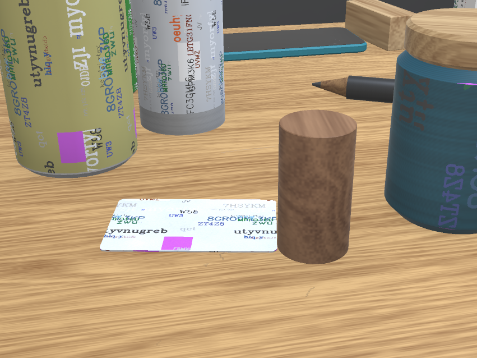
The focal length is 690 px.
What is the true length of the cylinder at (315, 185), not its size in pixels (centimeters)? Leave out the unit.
7.1
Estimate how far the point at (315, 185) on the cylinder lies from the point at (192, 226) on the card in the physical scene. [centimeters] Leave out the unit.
7.9
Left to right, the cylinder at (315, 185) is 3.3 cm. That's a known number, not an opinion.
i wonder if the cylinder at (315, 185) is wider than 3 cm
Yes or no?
Yes.
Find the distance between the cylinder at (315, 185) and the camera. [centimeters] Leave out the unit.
29.9
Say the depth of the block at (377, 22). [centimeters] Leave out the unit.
65
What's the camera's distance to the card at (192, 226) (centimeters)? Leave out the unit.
34.8
